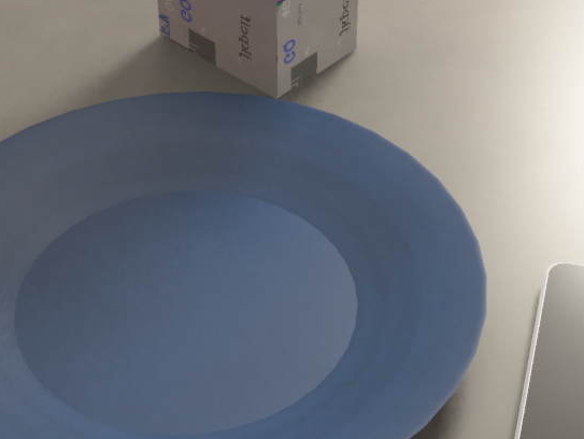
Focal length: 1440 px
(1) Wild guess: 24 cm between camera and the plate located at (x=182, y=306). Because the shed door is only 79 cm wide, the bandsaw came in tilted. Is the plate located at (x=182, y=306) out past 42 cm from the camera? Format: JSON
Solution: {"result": true}
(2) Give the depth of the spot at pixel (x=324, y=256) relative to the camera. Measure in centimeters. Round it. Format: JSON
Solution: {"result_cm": 67}
